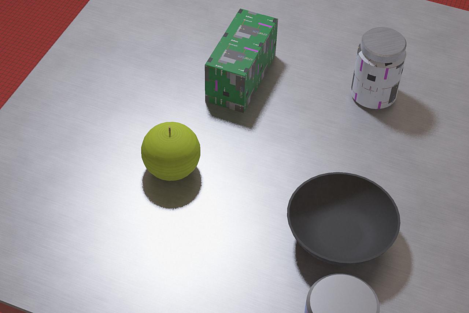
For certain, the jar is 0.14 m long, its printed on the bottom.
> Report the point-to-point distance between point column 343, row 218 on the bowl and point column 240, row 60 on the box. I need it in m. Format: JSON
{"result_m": 0.319}
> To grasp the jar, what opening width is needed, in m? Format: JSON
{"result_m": 0.079}
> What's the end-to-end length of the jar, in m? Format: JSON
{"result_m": 0.14}
